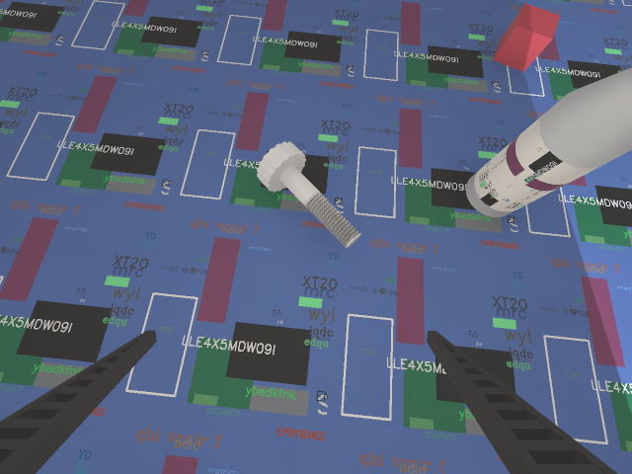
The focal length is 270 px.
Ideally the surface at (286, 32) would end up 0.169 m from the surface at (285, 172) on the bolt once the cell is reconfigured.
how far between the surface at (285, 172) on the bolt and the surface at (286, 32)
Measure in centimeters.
22.6 centimetres
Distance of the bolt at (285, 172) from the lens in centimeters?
24.9 centimetres
